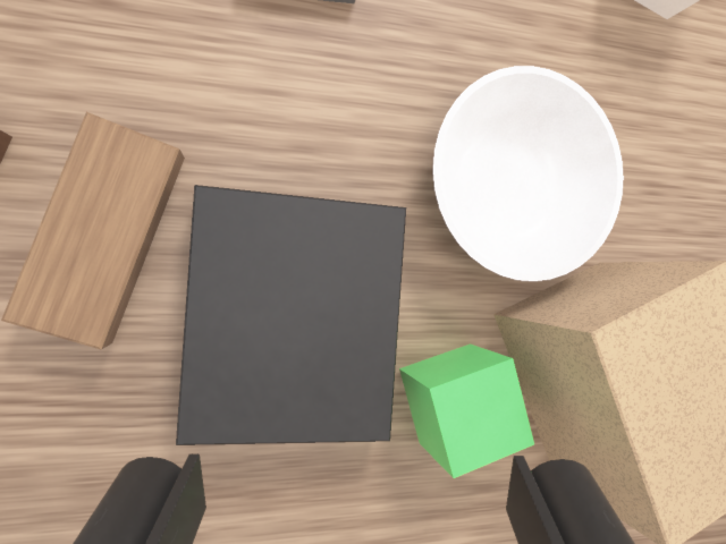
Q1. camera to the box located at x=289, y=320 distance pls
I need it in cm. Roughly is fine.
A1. 19 centimetres

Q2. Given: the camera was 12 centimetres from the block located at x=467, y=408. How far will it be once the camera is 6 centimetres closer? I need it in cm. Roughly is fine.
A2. 6 centimetres

